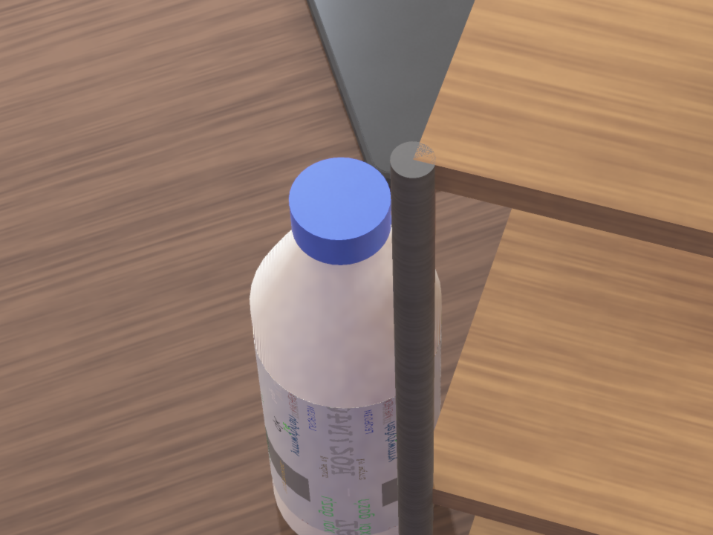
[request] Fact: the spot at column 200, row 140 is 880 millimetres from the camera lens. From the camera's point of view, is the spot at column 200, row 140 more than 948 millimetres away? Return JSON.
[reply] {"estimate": false}
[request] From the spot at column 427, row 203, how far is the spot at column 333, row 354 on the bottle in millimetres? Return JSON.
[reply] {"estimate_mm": 190}
